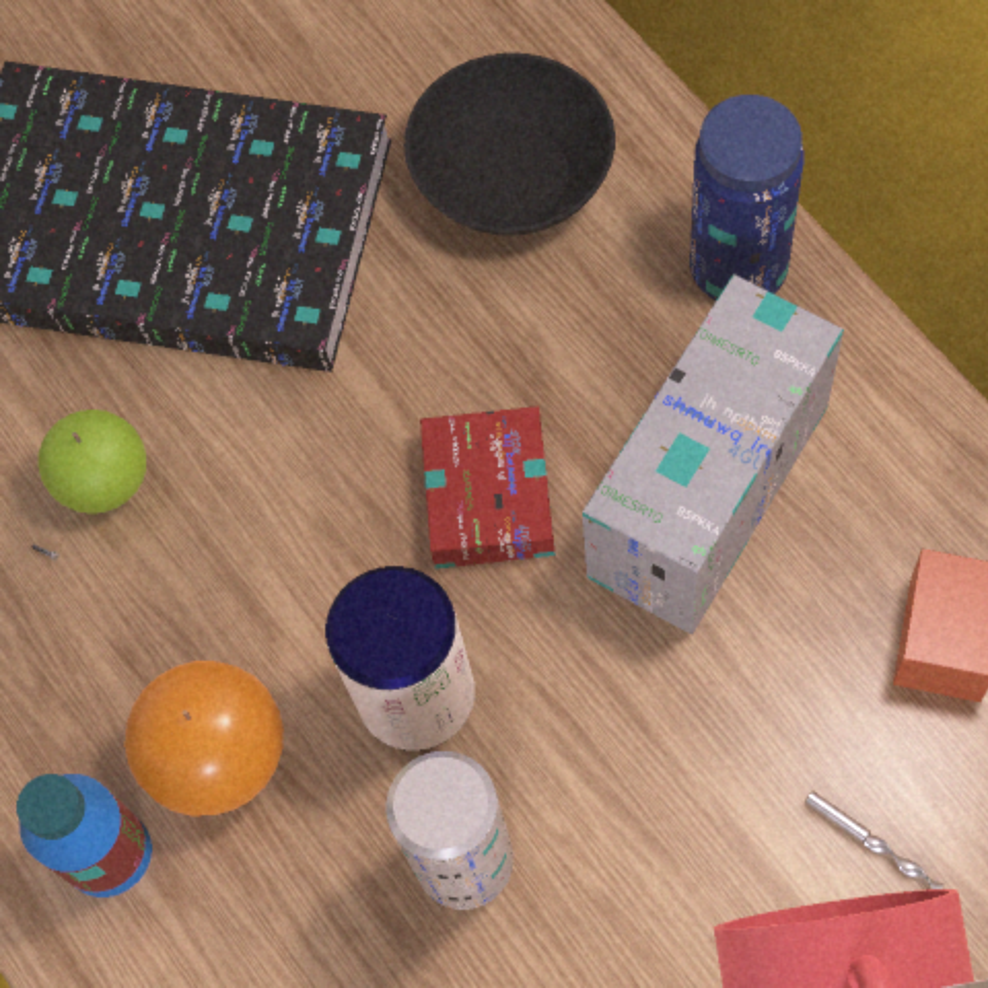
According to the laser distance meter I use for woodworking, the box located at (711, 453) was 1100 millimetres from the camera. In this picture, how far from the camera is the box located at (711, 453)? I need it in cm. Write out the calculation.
Depth = 110.0 cm (your figure)
There's nothing to calculate: the depth is 110.0 cm.
